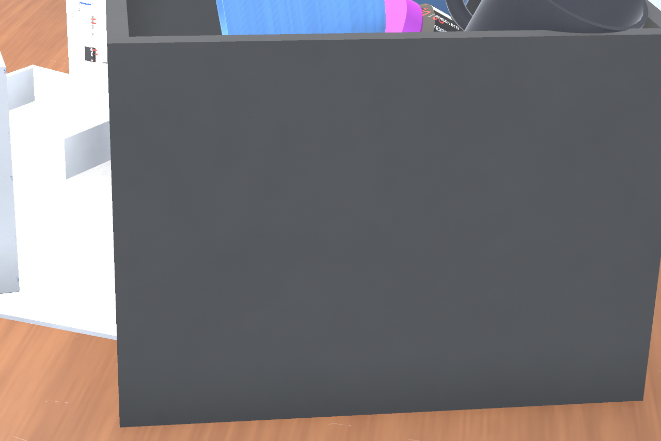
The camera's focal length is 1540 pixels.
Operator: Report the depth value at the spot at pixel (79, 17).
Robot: ~1.3 m
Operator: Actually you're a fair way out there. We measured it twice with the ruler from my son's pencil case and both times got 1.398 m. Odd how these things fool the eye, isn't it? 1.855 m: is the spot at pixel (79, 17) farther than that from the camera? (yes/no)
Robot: no
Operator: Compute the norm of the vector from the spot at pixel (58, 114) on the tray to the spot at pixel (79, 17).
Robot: ~0.091 m
